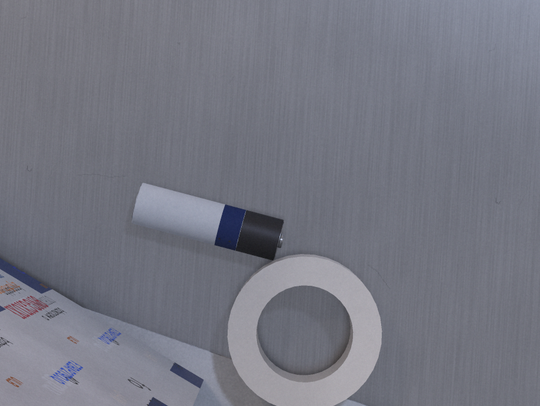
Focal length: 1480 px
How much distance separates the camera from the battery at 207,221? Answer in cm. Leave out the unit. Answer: 49.7
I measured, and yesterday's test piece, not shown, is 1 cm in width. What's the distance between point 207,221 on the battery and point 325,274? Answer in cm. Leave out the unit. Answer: 4.3
